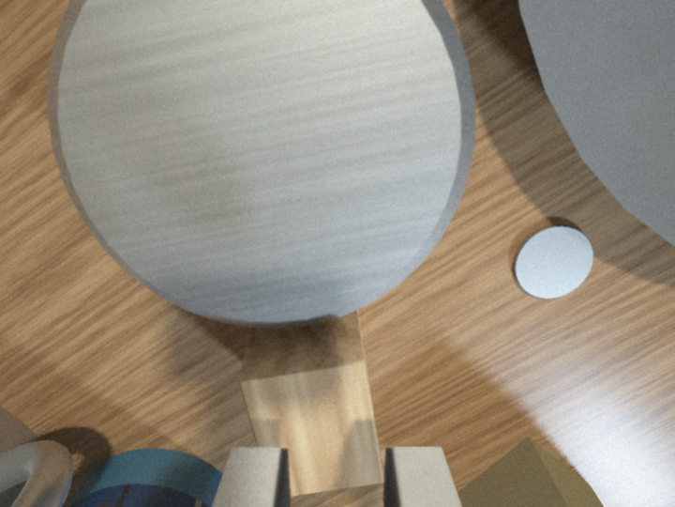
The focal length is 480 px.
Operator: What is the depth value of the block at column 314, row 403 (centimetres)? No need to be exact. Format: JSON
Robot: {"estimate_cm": 11}
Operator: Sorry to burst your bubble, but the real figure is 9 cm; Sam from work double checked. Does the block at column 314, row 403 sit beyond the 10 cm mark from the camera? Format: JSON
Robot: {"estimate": false}
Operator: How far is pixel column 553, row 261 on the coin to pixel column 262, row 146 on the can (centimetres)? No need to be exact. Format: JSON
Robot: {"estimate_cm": 8}
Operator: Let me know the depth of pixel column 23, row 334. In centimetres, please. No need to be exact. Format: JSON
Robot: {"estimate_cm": 12}
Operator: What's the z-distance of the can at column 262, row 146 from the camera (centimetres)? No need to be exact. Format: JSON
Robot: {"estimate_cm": 8}
